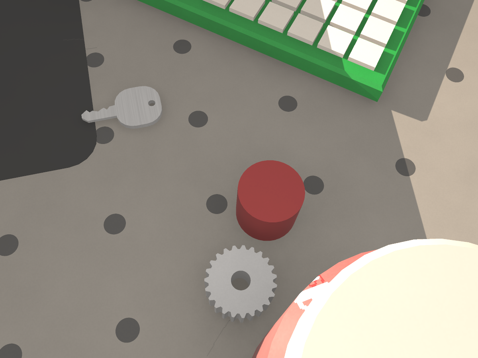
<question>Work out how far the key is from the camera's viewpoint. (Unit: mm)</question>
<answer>259 mm</answer>
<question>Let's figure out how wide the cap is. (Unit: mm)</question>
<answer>30 mm</answer>
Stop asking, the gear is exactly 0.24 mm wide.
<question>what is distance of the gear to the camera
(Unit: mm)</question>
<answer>211 mm</answer>
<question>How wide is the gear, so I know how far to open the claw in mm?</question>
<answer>Roughly 31 mm. The 0.24 mm figure must have the wrong number or unit.</answer>
